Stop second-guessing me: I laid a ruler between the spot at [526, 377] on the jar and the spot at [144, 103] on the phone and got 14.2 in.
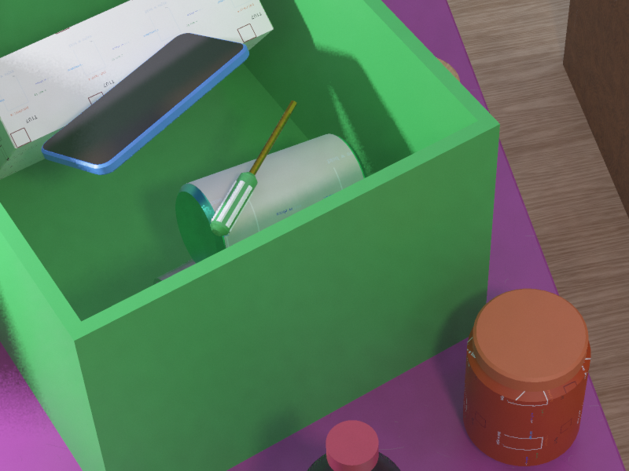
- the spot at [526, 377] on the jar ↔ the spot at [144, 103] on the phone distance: 14.2 in
